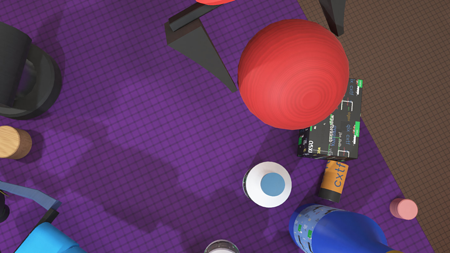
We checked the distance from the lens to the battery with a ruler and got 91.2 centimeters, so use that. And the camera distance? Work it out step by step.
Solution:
Depth = 91.2 cm (from the question)
There's nothing to calculate: the depth is 91.2 cm.
